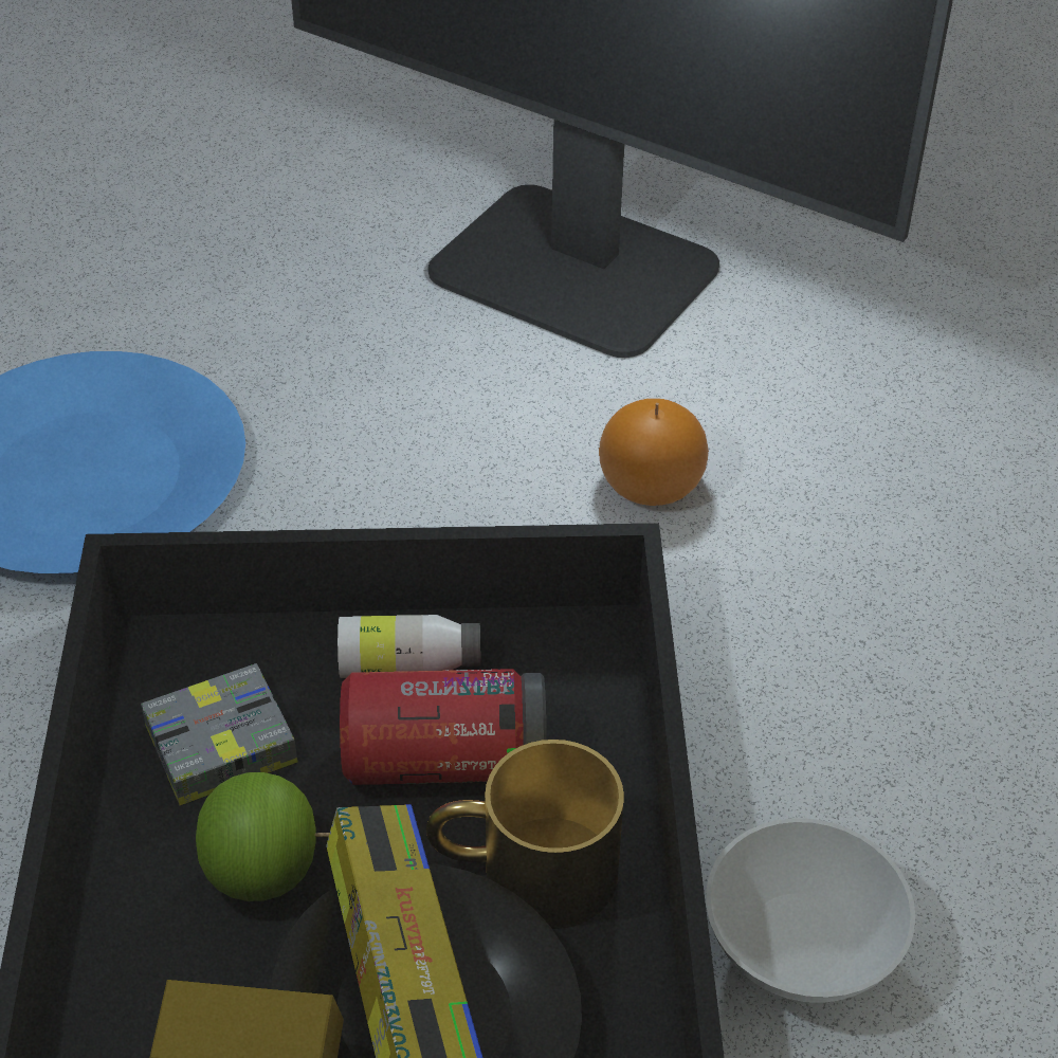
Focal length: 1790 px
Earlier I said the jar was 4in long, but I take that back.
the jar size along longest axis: 5in
